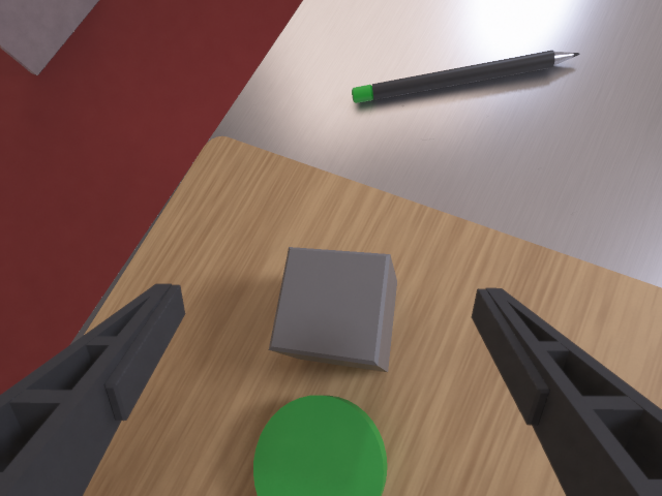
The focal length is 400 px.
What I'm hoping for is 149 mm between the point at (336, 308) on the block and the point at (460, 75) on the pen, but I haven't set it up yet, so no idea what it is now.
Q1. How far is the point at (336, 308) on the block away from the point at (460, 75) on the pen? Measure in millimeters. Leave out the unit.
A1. 146

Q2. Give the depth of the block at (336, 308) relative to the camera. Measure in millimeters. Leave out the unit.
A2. 149

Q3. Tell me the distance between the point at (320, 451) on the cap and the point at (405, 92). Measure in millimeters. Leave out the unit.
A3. 182

